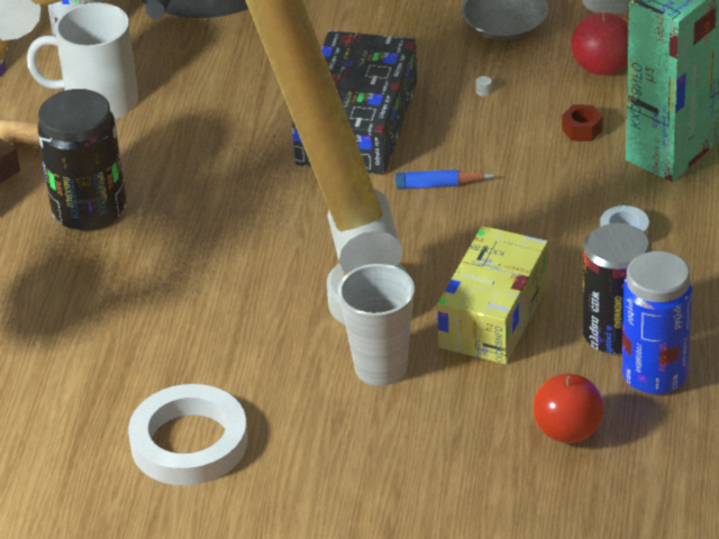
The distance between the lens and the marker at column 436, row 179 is 2.79 m.
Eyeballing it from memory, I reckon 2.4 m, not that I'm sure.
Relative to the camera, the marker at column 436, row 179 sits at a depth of 2.79 m.
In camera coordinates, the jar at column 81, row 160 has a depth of 2.71 m.
